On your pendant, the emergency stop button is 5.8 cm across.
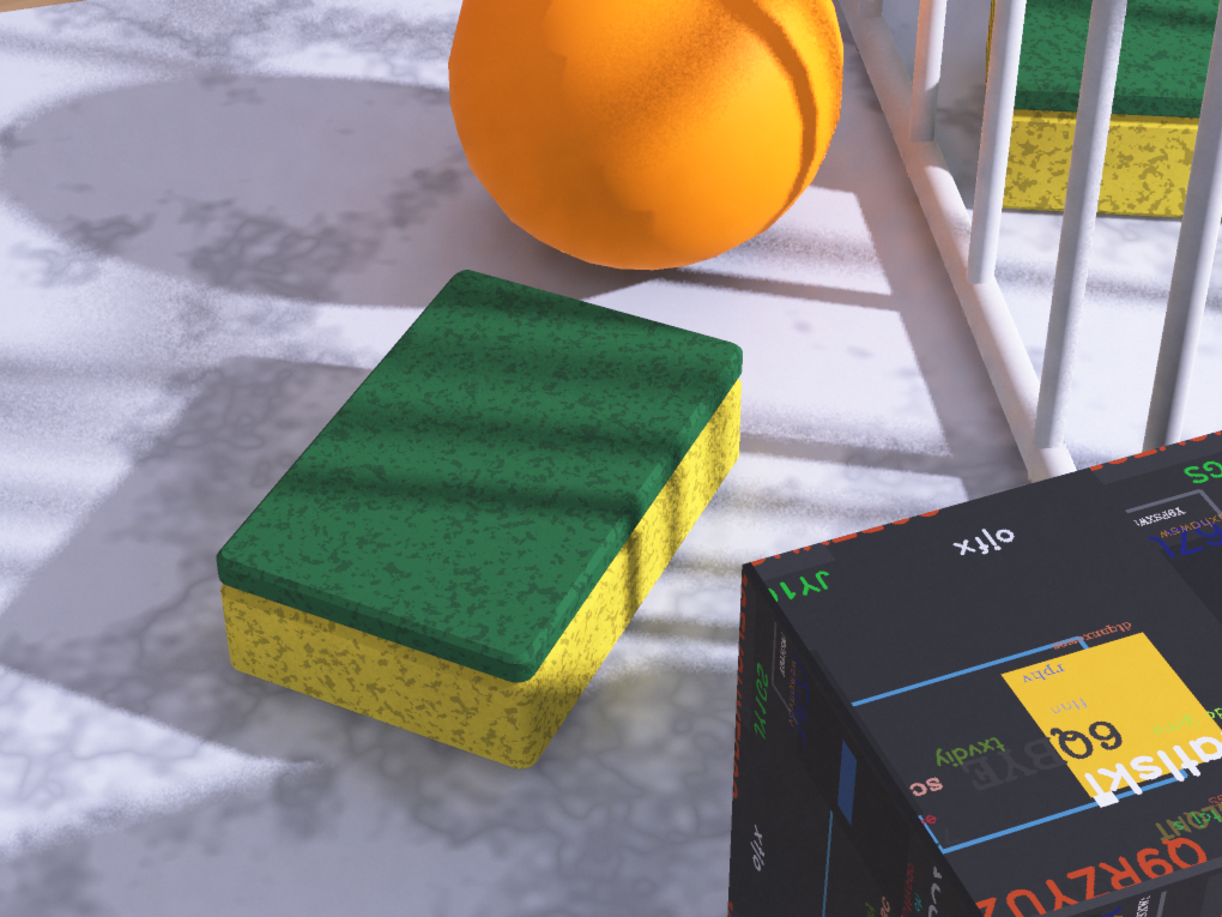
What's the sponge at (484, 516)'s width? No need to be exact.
roughly 6 cm

